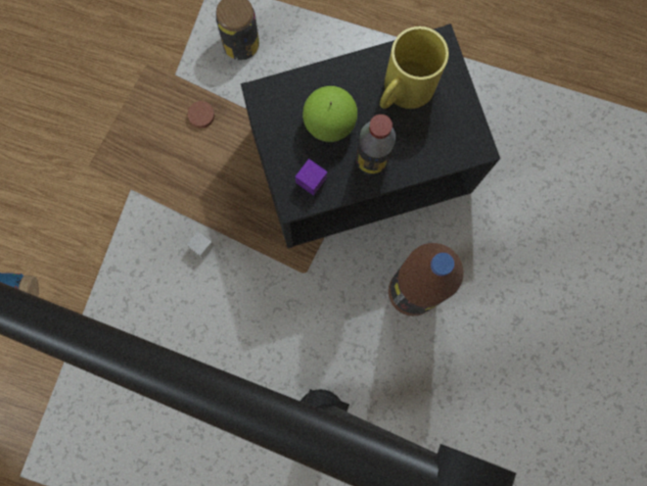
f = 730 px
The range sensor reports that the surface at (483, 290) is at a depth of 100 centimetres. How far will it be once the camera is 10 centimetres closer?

90 centimetres

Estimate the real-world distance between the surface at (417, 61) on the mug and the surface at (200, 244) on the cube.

approximately 37 centimetres

